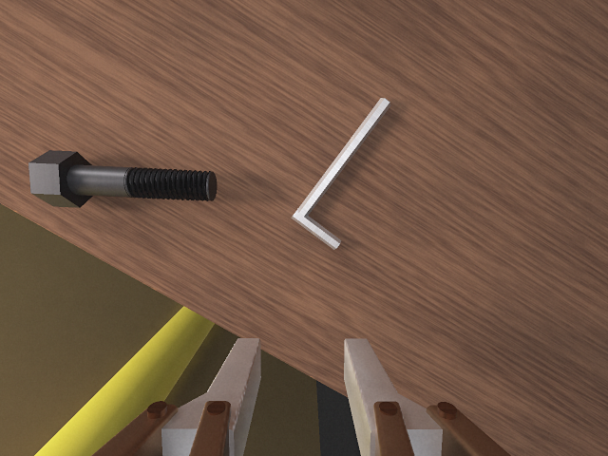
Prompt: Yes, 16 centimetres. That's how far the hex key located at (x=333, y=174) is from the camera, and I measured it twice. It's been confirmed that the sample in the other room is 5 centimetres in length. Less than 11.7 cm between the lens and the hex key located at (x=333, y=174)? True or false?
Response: false

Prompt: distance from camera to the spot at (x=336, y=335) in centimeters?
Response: around 17.9 cm

